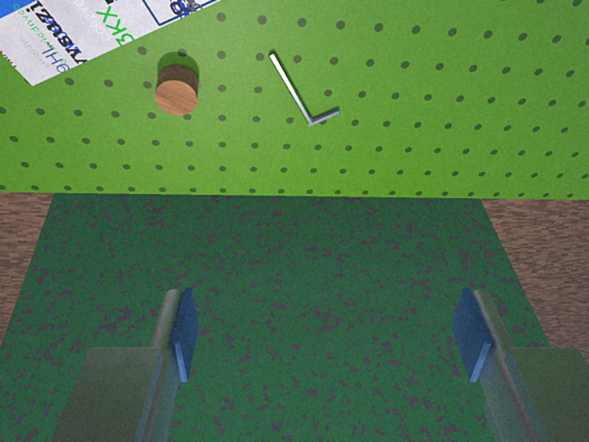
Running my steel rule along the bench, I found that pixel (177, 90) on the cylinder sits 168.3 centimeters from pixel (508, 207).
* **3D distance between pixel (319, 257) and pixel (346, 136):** 36.3 centimeters.
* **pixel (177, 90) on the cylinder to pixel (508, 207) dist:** 168.3 centimeters.
